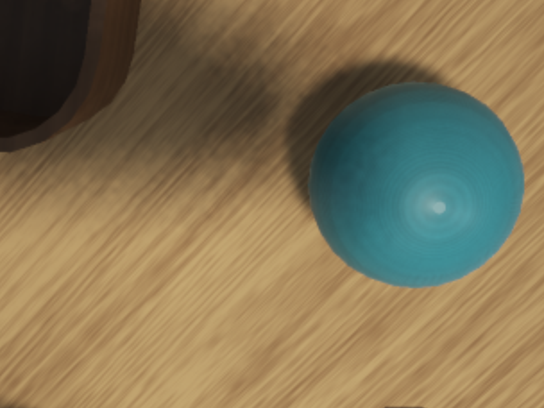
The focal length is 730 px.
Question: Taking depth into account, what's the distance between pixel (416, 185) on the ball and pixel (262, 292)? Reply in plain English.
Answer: ~9.5 cm

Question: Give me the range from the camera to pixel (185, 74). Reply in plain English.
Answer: I'd estimate 26.6 cm.

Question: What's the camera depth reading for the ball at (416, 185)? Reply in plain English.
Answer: It's roughly 21.2 cm from the lens.

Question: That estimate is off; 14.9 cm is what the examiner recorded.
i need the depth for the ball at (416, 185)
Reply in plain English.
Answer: The camera is 14.9 cm from the ball at (416, 185).

